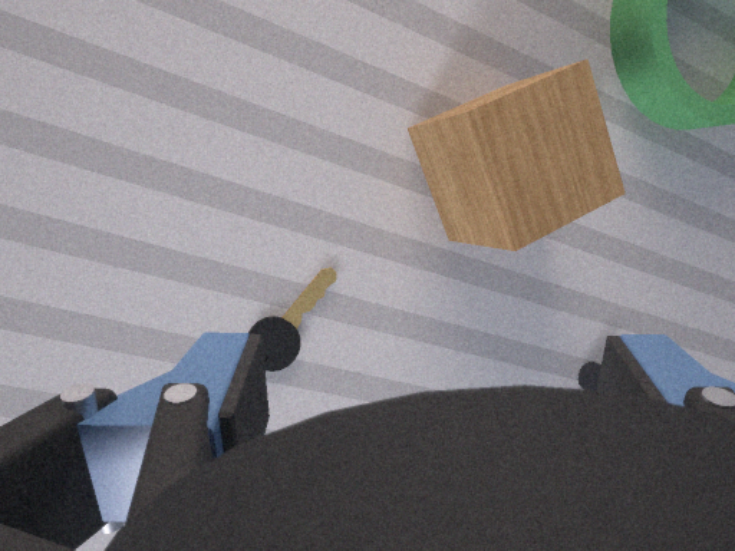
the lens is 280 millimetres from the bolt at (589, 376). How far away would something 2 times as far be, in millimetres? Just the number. 560
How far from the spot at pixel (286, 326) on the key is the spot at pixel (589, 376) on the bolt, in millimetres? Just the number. 151
